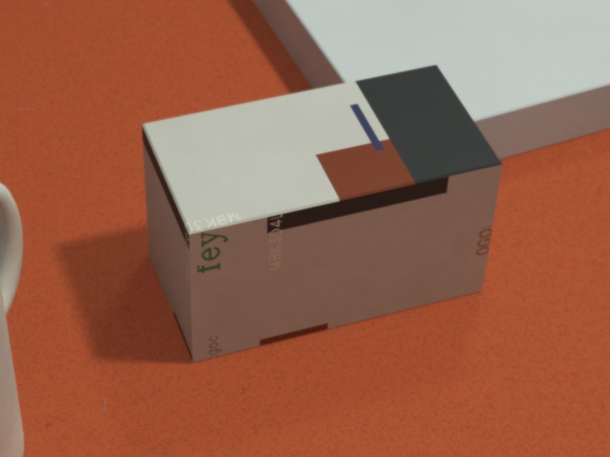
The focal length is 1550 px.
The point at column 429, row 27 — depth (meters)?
0.768 m.

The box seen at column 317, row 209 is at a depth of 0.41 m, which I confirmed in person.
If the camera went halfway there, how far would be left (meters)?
It works out to 0.205 m.

